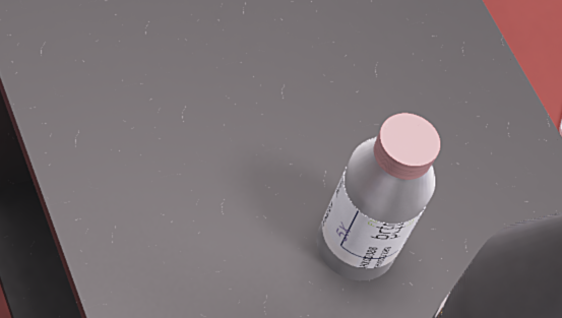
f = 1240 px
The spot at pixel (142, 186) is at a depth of 26.7in.
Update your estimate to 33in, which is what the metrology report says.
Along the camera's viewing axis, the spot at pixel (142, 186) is 33in out.
